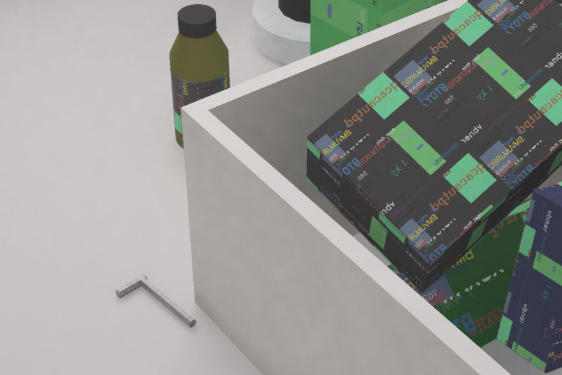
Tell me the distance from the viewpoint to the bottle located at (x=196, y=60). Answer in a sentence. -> The camera depth at the bottle located at (x=196, y=60) is 980 millimetres.
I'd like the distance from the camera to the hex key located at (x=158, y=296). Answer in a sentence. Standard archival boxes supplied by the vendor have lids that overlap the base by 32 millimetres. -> The range from the camera to the hex key located at (x=158, y=296) is 897 millimetres.
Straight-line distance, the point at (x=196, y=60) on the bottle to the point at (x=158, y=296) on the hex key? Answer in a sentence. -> The vector from the point at (x=196, y=60) on the bottle to the point at (x=158, y=296) on the hex key has a length of 196 millimetres.
